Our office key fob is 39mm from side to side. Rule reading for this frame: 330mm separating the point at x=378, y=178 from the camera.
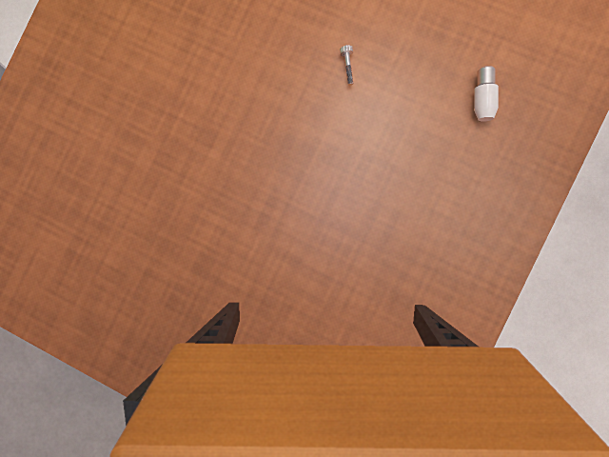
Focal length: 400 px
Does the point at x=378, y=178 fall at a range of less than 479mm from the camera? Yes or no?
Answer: Yes
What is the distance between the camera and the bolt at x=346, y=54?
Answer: Depth: 329mm.
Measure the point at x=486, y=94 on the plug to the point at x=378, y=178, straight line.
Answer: It comes to 103mm.
